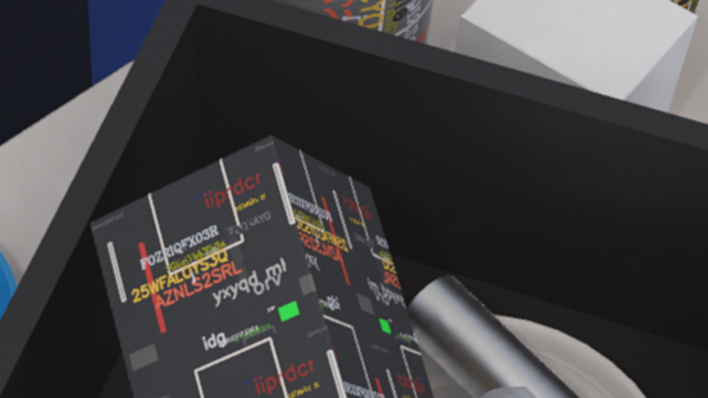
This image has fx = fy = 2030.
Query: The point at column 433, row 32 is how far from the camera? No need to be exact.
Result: 91 cm.
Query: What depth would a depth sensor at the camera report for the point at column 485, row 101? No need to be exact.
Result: 74 cm.
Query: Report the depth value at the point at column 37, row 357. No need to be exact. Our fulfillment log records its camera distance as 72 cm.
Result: 72 cm.
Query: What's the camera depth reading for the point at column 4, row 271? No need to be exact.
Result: 83 cm.
